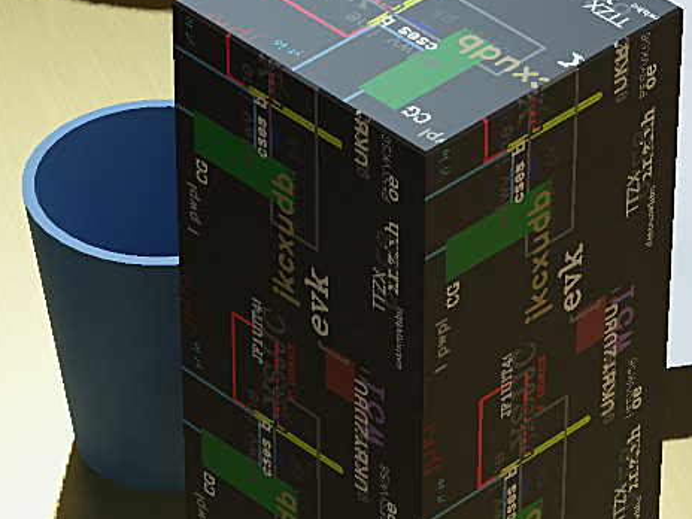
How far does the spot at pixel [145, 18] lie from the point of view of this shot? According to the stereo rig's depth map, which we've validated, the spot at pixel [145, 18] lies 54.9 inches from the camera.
54.9 inches
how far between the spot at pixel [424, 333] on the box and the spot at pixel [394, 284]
0.5 inches
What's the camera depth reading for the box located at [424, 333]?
41.3 inches
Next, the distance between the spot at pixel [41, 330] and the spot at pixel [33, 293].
0.6 inches
